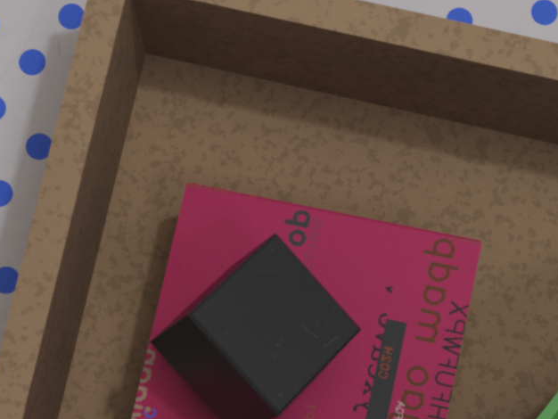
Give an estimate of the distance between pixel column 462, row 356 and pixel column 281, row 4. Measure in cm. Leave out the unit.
13.7
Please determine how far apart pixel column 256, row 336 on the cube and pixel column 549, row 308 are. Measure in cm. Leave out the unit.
13.4
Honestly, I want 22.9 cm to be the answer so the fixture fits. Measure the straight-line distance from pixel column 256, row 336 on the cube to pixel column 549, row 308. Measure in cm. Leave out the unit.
13.4
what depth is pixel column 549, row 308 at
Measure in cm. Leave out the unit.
41.3
